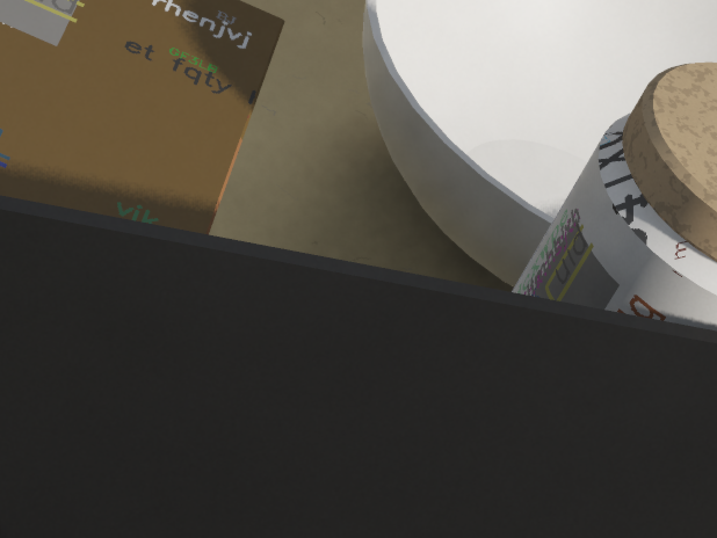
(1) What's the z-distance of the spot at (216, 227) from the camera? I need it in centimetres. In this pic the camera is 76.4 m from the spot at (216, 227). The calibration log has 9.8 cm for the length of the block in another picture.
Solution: 76.4 m can't be right. It looks like about 76.4 cm.
